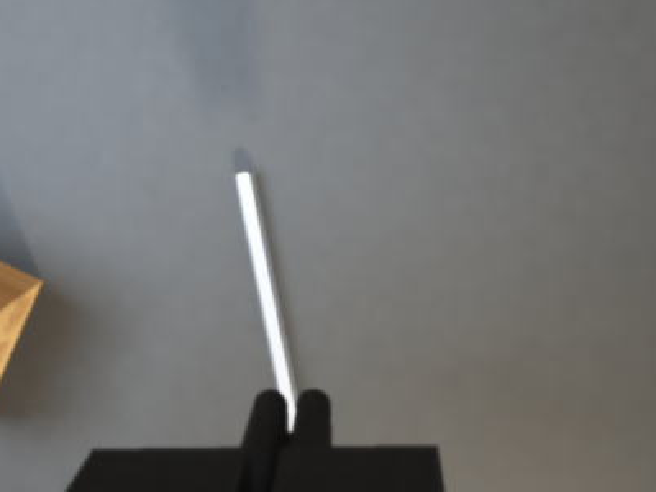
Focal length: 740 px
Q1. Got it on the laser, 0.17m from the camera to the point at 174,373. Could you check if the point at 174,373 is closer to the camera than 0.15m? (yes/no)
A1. No

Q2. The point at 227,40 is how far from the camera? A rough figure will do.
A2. ~0.15m

